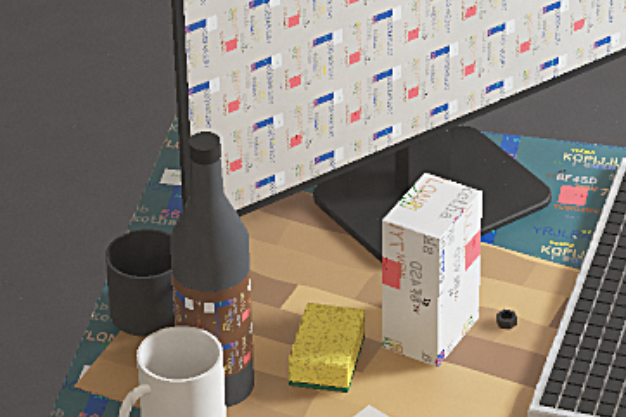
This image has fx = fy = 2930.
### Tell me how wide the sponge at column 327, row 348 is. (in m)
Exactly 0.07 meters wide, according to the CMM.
0.07 meters

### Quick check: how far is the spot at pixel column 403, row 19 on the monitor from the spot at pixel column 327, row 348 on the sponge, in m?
0.38 meters

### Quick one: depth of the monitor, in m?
3.27 meters

